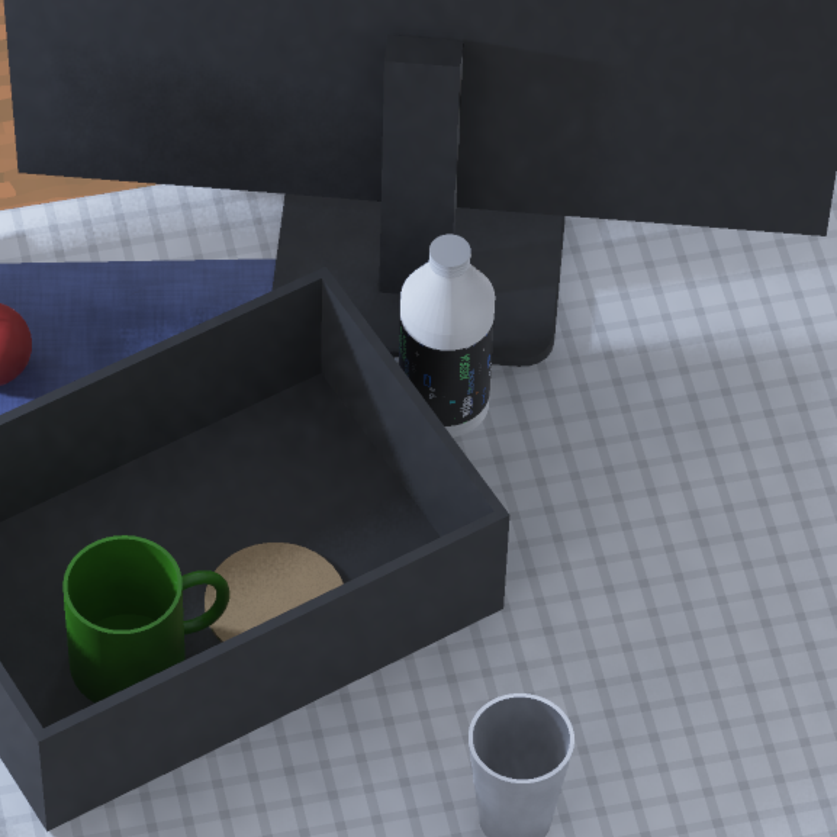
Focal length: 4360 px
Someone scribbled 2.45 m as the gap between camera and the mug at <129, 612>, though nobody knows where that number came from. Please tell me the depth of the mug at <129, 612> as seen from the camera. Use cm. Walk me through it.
Actual size ~ 10.8 cm
Endpoints: (66, 636), (204, 570)
Size in the image = sqrt((204 - 66)**2 + (636 - 570)**2) = 153 px
Depth = focal length * actual size / size in the image = 4360 * 10.8 / 153 = 307.8 cm
